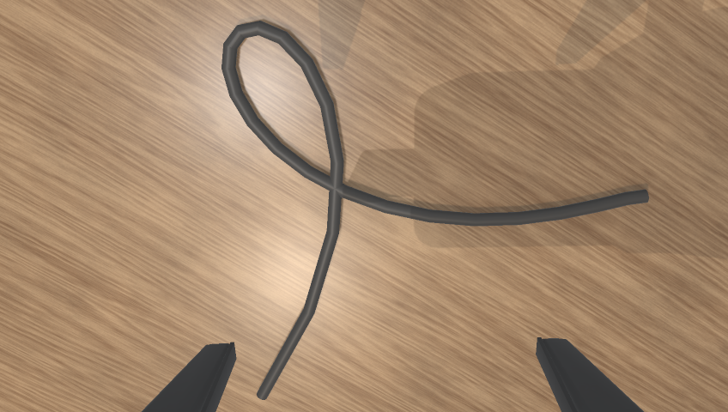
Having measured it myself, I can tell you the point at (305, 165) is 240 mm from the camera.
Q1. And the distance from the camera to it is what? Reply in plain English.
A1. In camera coordinates, the point at (305, 165) has a depth of 240 mm.

